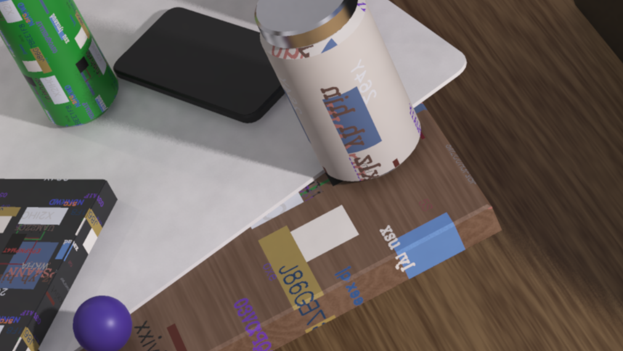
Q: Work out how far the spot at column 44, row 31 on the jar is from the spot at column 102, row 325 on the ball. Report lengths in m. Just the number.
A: 0.26
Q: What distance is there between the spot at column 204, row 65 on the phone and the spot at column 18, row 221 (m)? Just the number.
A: 0.19
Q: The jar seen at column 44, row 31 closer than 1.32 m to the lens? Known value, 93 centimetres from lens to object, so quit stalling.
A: Yes
